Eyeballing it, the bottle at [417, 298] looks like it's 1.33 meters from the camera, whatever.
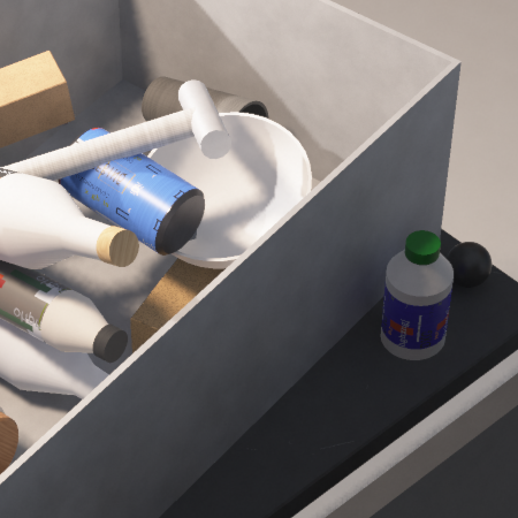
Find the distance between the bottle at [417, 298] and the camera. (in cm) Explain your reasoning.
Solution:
True size ≈ 5.7 cm
Endpoints: (385, 292), (450, 298)
Size in pixels = √((450 − 385)² + (298 − 292)²) = 65 px
Focal length ≈ 1880 px
Distance from the camera = focal length × true size / size in pixels = 1880 × 5.7 / 65 = 164.9 cm
